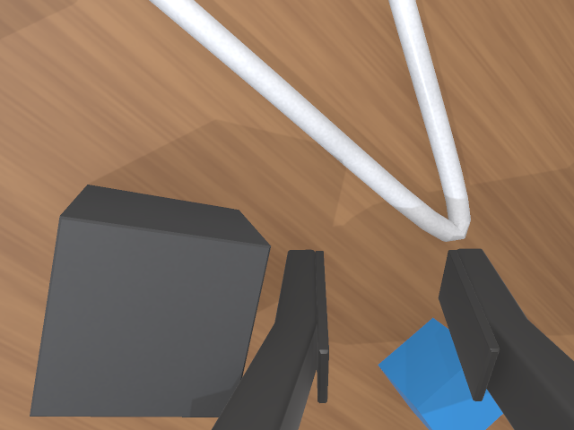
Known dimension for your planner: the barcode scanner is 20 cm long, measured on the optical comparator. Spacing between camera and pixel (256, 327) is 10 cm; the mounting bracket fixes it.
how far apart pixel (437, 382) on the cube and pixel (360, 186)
4.4 cm

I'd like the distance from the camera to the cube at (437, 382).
9.6 cm

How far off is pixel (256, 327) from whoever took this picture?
10 cm

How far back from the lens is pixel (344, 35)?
9.2 cm

